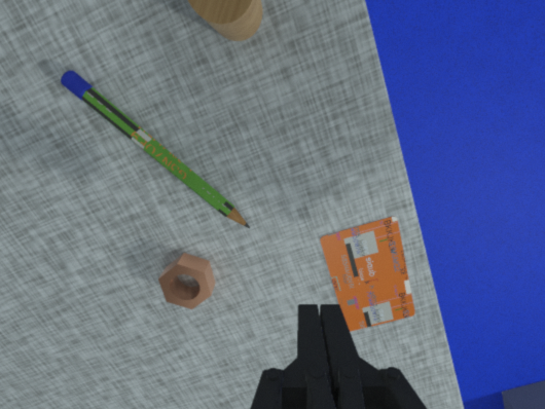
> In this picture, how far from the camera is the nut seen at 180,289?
The camera is 9.3 inches from the nut seen at 180,289.
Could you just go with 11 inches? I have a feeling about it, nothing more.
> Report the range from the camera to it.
9.3 inches.
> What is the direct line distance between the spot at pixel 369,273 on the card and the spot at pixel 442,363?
My estimate is 4.4 inches.
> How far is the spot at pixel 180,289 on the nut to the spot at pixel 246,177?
Around 3.7 inches.
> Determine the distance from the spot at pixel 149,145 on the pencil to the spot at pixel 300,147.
Looks like 3.6 inches.
